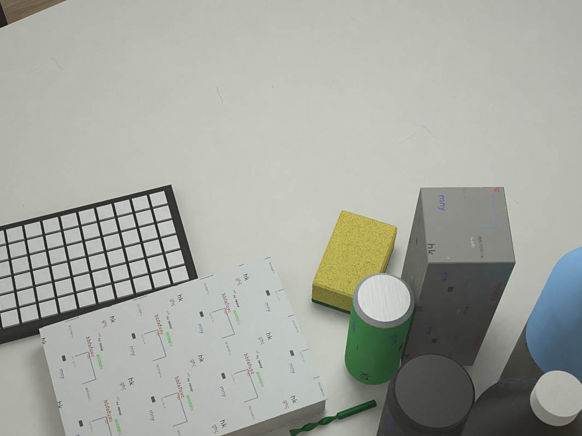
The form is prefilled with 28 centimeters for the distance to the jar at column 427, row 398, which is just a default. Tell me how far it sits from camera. 76.2 centimeters.
